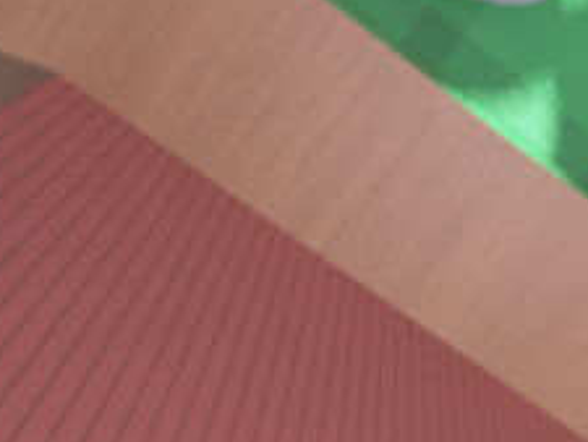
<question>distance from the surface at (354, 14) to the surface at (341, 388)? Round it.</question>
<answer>73 centimeters</answer>
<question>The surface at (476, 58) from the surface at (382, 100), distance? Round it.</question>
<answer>90 centimeters</answer>
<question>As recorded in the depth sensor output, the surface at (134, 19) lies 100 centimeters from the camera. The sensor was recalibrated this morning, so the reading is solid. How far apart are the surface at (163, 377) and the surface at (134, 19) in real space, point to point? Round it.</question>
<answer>40 centimeters</answer>
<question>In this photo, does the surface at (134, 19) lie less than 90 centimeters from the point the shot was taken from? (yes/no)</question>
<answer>No</answer>
